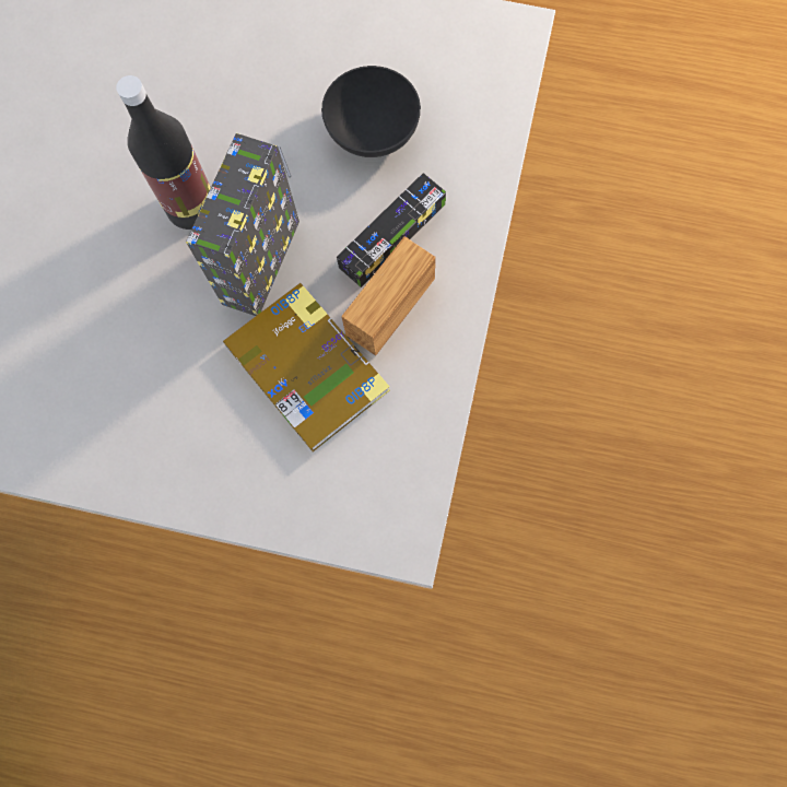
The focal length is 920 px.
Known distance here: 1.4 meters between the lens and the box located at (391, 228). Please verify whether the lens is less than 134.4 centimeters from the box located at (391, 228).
No

